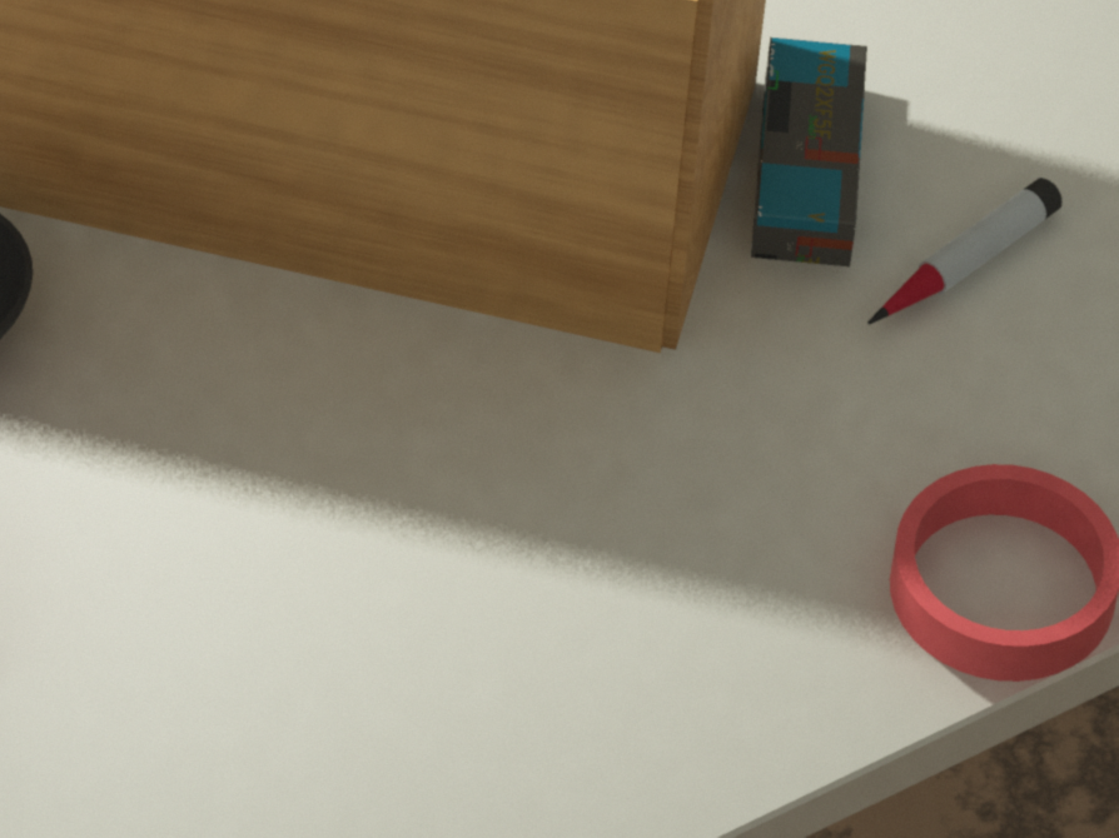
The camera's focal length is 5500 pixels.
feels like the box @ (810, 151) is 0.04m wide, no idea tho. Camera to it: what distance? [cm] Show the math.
Physical size: about 4.2 cm
Opposite edges: (760, 148), (859, 155)
Apparent size = sqrt((859 - 760)^2 + (155 - 148)^2) = 99 px
Depth = focal length * physical size / apparent size = 5500 * 4.2 / 99 = 233.3 cm
